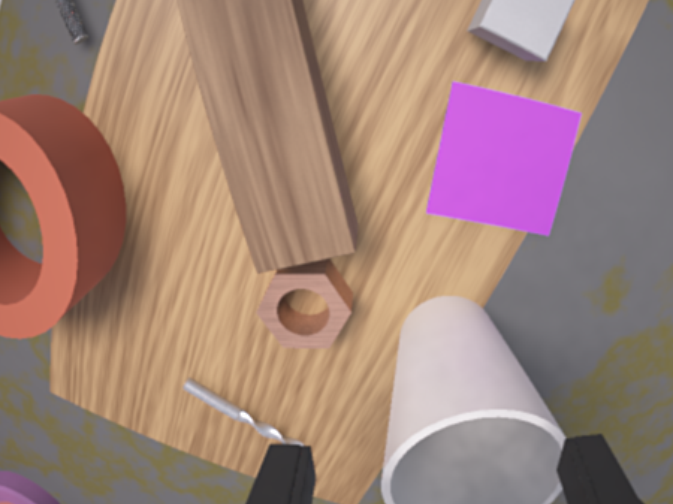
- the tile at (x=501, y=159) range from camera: 20.7 centimeters
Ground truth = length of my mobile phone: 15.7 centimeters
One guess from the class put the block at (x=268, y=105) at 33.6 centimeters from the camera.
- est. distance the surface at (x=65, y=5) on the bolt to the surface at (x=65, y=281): 12.8 centimeters
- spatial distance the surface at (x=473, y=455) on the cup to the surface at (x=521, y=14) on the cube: 18.5 centimeters
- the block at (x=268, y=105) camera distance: 17.6 centimeters
